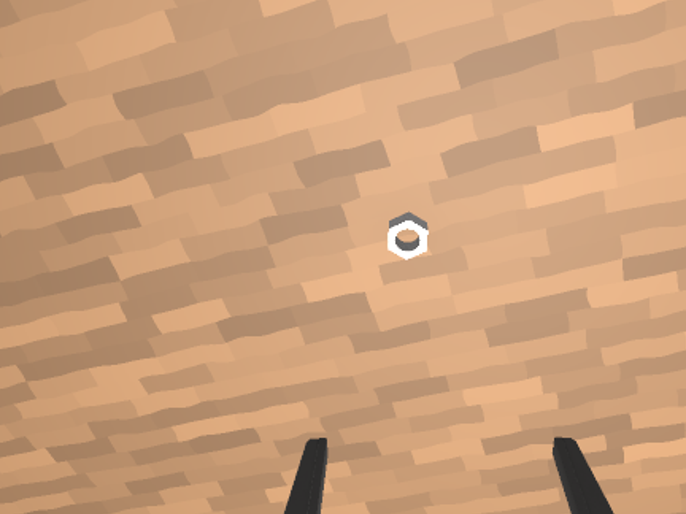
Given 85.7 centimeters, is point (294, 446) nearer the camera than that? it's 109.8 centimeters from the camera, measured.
no
